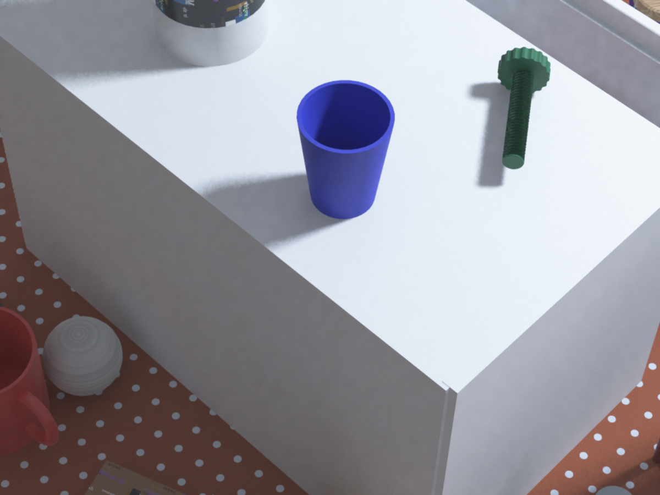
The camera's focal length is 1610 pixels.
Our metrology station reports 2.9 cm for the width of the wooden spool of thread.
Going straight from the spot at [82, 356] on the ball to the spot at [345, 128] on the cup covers 34.4 cm.
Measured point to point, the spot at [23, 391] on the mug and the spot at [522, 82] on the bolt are 46.4 cm apart.
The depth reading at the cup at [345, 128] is 111.8 cm.
